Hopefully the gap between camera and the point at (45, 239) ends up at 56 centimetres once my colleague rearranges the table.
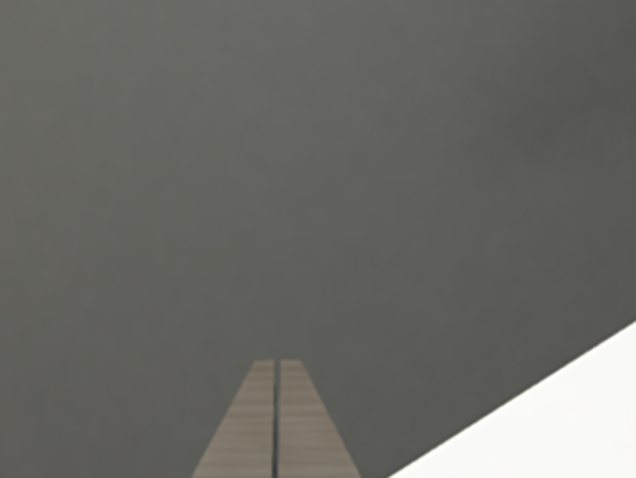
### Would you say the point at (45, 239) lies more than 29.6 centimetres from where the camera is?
no

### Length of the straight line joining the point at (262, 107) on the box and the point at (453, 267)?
Approximately 4 centimetres.

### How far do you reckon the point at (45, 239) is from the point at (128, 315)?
It comes to 1.8 centimetres.

